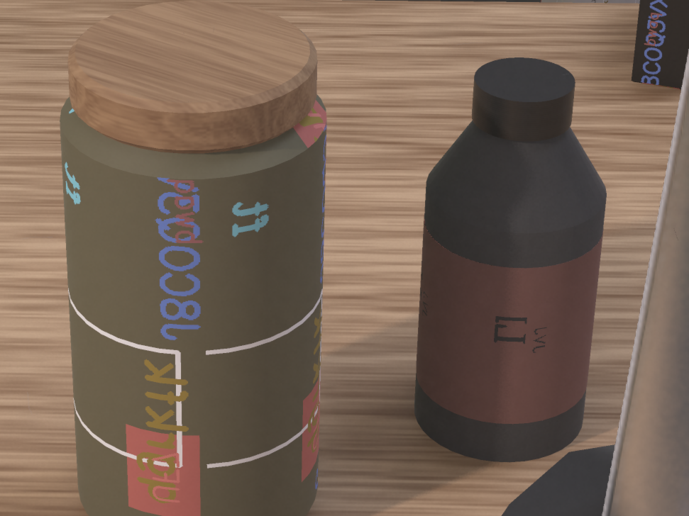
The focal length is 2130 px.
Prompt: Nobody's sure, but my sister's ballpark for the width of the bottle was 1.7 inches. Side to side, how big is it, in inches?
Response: 2.1 inches.

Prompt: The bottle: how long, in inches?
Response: 5.1 inches.

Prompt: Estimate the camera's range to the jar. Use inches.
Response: 22.6 inches.

